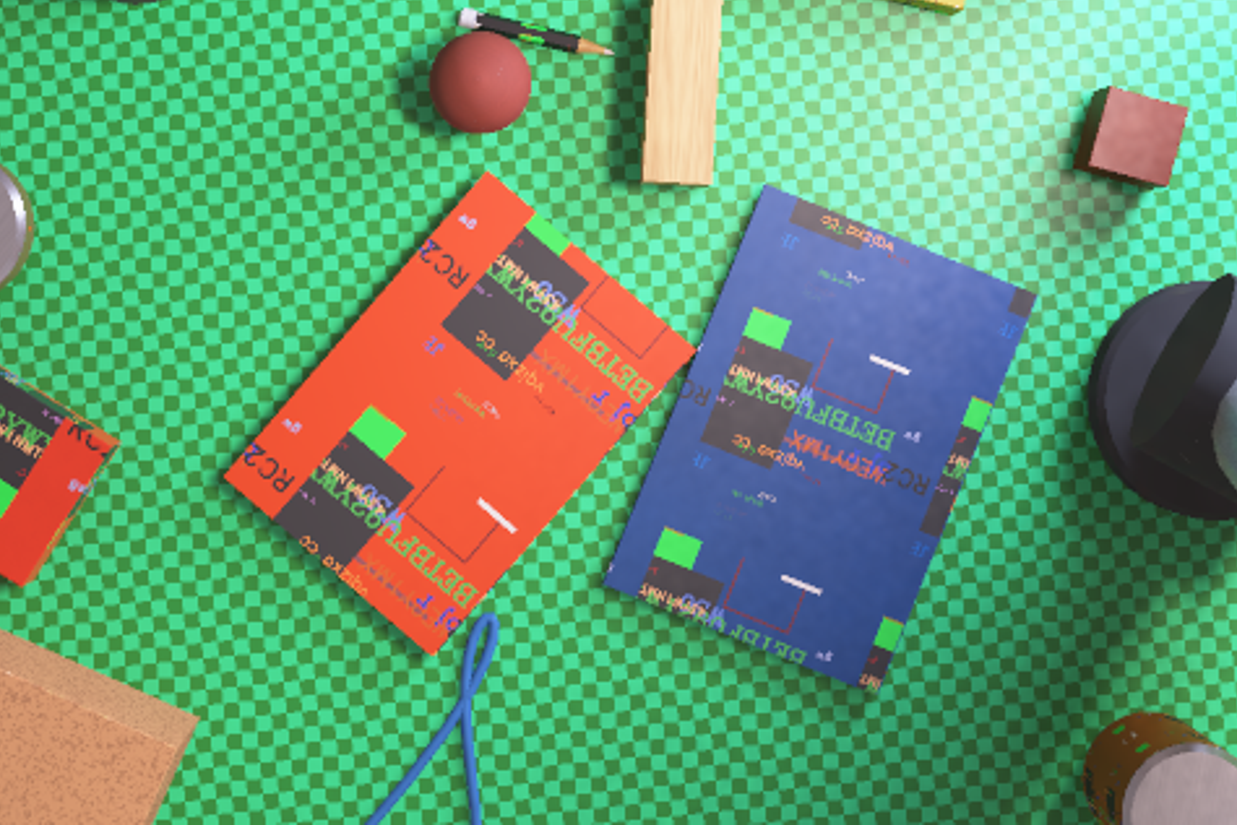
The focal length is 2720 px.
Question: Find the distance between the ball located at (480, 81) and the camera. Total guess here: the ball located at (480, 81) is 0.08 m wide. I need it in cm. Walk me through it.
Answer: Physical size ≈ 5.4 cm
Endpoints: (430, 83), (529, 83)
Size in the image = 529 - 430 = 99 px
Distance = focal length * physical size / size in the image = 2720 * 5.4 / 99 = 148.4 cm
